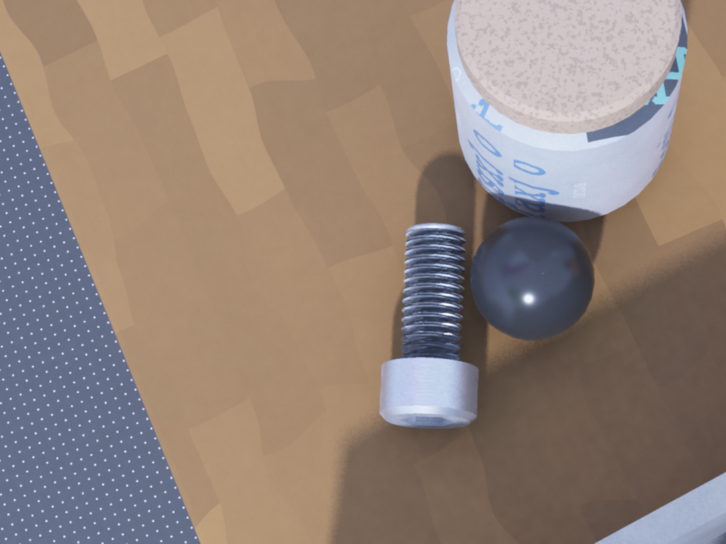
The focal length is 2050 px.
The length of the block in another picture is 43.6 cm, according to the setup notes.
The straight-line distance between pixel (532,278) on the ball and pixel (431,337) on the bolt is 3.9 cm.
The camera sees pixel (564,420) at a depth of 66.3 cm.
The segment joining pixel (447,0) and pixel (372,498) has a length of 17.3 cm.
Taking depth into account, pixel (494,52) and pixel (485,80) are 0.9 cm apart.
